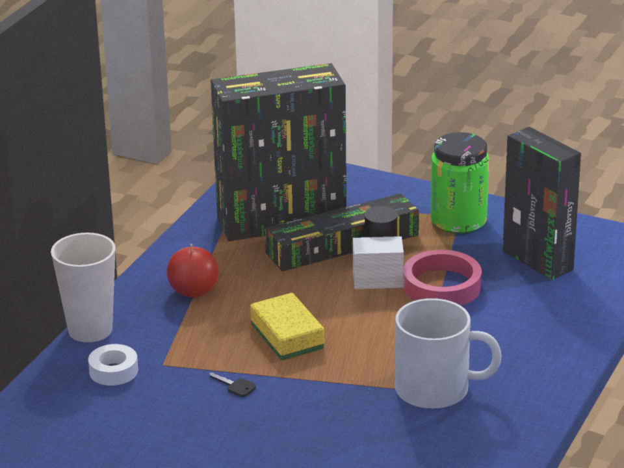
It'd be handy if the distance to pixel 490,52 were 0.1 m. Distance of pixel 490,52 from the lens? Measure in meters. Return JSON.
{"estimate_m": 4.94}
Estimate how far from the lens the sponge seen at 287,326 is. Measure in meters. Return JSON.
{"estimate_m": 2.31}
